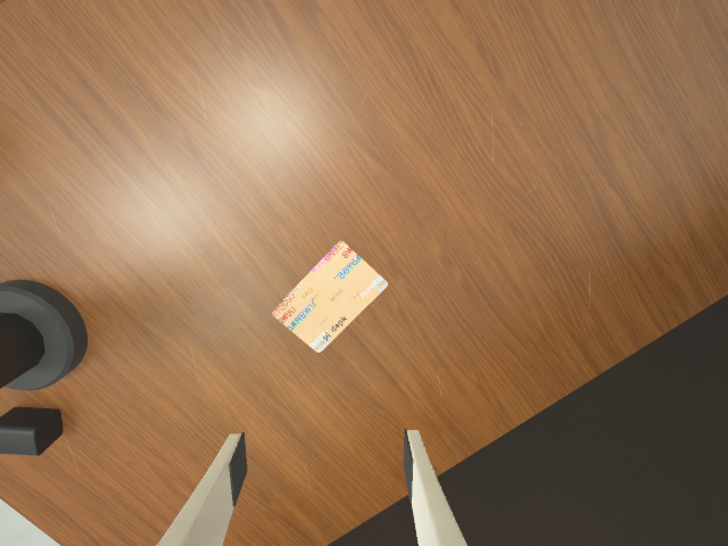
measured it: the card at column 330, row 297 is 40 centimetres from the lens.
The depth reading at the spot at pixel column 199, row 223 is 37.8 centimetres.
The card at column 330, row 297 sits 40 centimetres from the camera.
